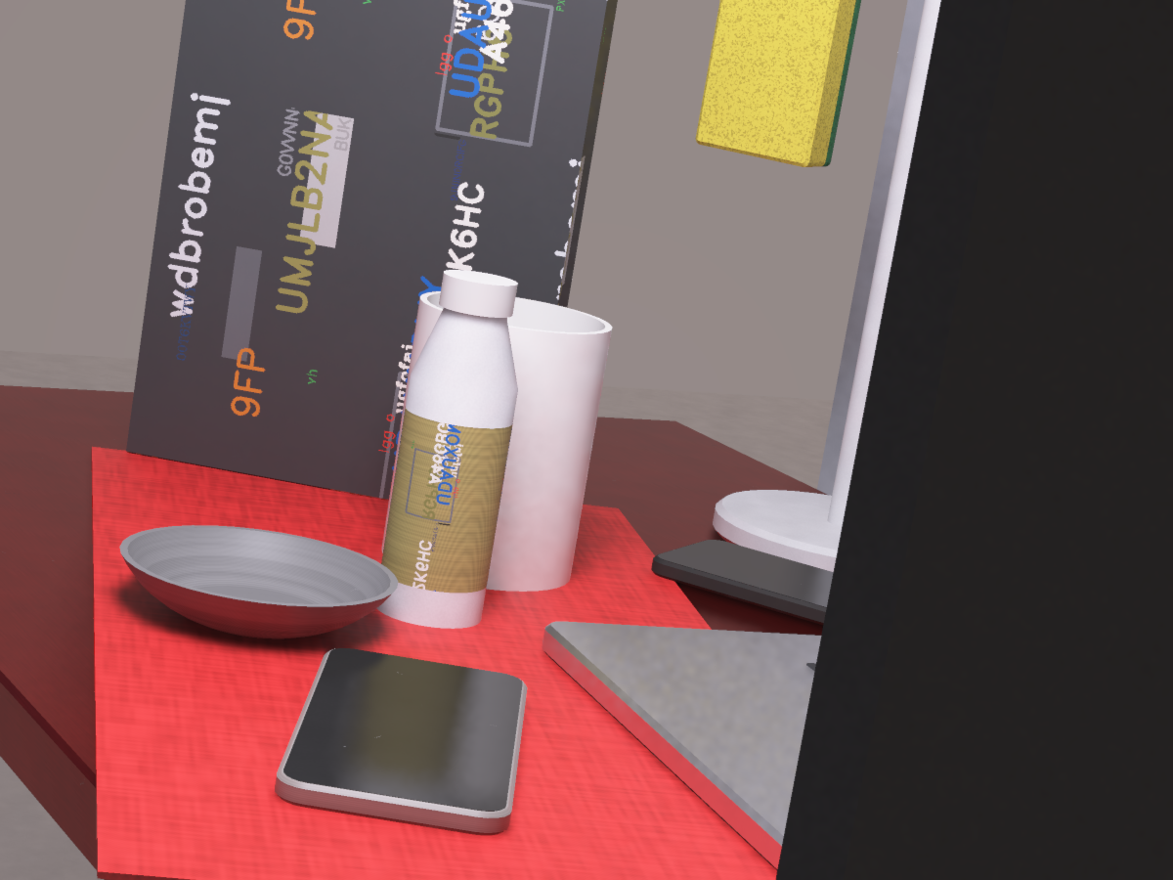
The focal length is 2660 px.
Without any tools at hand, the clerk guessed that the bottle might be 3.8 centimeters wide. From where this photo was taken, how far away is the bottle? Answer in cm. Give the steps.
Actual size ≈ 4.4 cm
Opposite edges: (399, 441), (507, 457)
Apparent size = sqrt((507 - 399)^2 + (457 - 441)^2) = 109 px
Depth = focal length * actual size / apparent size = 2660 * 4.4 / 109 = 107.4 cm
